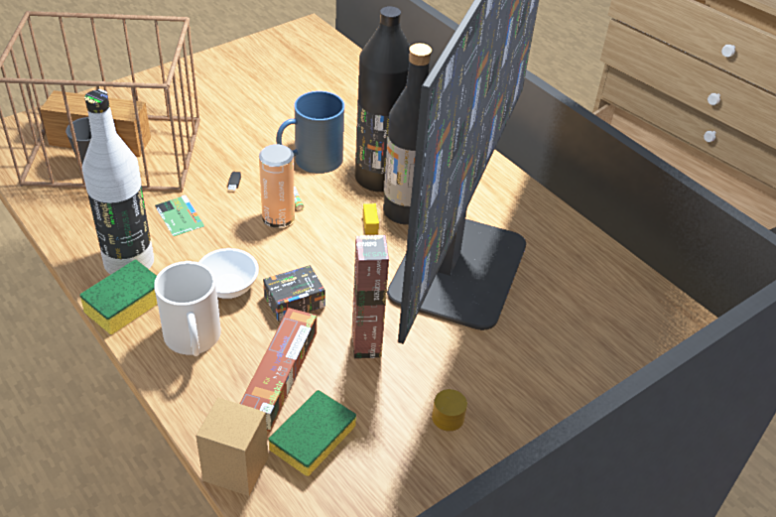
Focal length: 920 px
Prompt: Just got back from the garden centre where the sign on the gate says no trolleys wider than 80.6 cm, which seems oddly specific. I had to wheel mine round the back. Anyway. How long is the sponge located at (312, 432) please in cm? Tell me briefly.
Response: Roughly 10.5 cm at its longest.

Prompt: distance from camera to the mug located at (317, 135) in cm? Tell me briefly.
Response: Approximately 152.7 cm.

